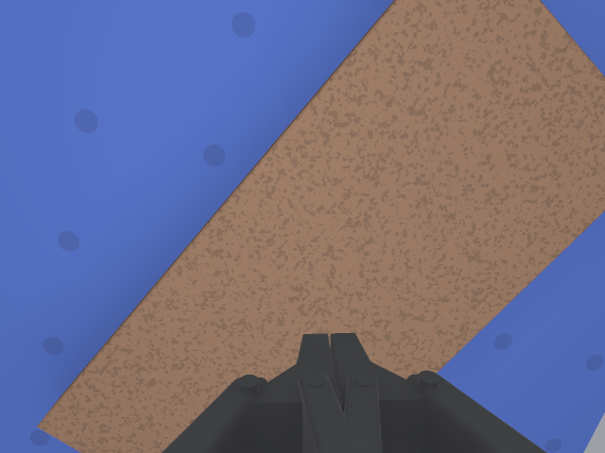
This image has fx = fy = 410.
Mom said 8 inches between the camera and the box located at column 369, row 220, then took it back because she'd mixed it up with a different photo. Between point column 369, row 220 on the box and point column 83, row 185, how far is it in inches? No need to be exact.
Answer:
5 inches
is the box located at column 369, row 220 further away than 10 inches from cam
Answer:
no
